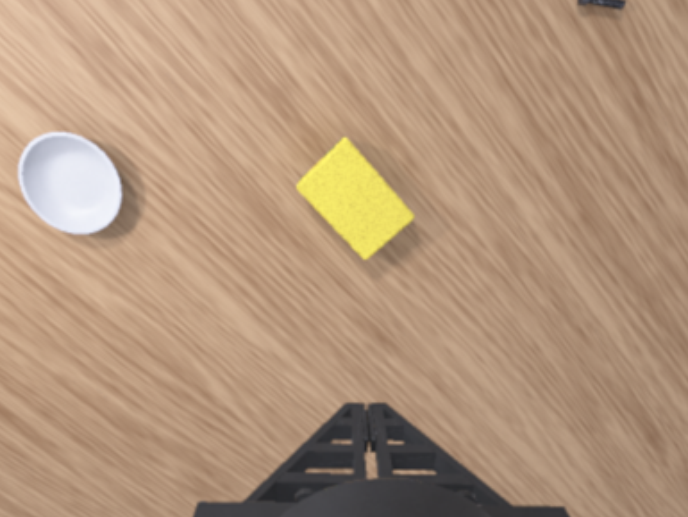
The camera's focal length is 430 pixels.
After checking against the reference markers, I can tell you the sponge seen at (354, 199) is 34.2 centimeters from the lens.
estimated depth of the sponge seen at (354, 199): 34.2 centimeters
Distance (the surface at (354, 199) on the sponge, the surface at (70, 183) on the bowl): 23.5 centimeters
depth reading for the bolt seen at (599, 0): 32.6 centimeters
